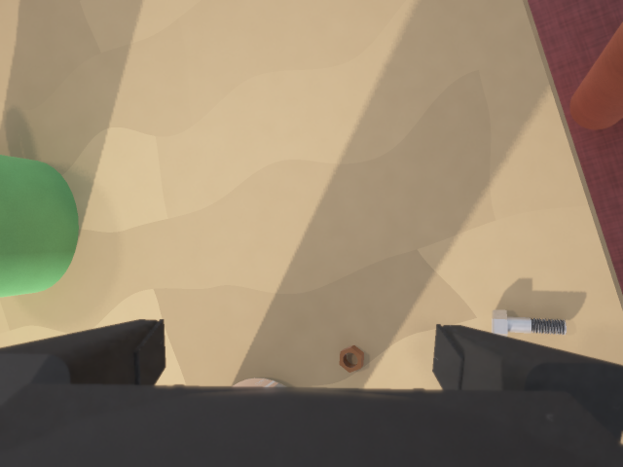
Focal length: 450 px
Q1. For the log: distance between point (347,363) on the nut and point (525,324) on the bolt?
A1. I get 7.4 cm.

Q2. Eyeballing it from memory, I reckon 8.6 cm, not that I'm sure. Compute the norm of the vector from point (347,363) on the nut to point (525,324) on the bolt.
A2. That's roughly 7.4 cm.

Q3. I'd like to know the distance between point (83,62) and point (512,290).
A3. roughly 25.2 cm

